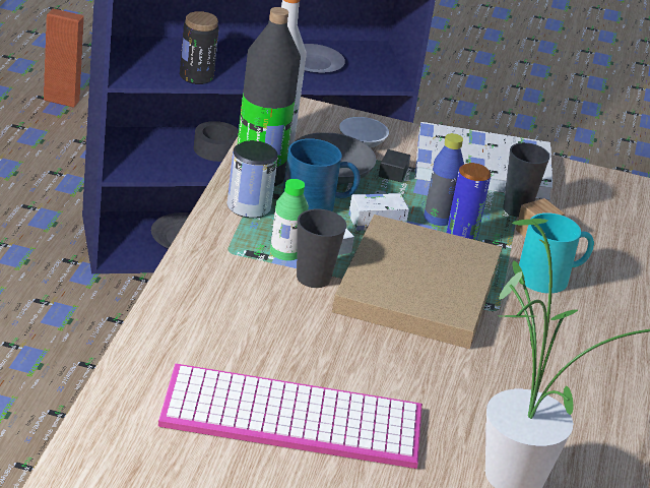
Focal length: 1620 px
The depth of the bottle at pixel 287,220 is 2.5 m.
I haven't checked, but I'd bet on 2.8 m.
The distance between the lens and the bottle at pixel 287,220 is 2.5 m.
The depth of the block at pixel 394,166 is 2.8 m.
